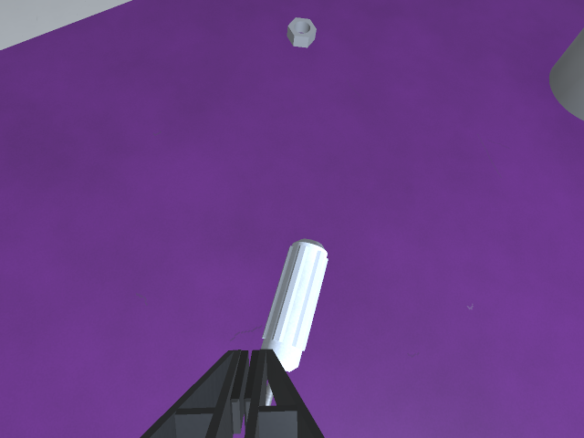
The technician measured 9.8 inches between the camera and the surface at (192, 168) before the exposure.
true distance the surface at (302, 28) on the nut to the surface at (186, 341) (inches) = 9.9
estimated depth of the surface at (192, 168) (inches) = 9.8
